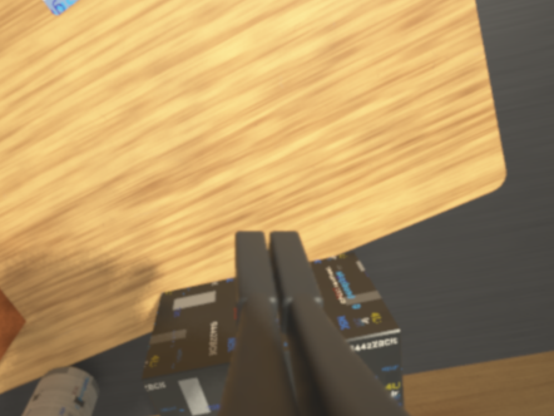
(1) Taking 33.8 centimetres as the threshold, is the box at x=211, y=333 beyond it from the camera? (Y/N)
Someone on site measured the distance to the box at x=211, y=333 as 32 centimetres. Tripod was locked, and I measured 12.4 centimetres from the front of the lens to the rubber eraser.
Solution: N
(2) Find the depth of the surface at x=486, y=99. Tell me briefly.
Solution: It's 34.4 centimetres away.
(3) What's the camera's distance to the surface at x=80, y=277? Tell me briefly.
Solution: 36.4 centimetres from the camera.
